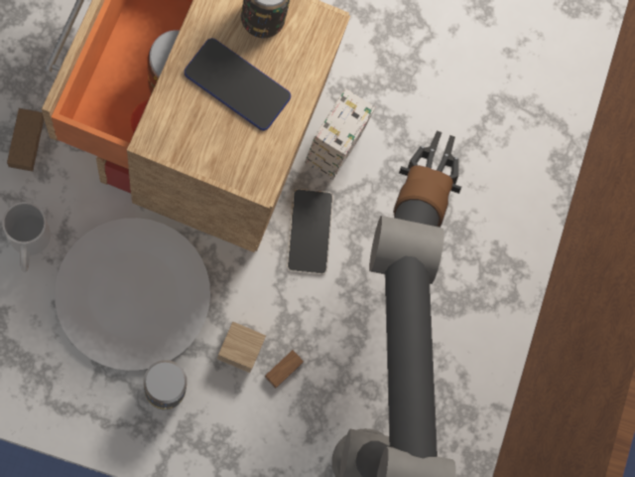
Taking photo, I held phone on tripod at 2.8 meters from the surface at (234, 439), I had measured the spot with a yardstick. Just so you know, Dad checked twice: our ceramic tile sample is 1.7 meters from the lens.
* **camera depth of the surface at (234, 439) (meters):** 2.8
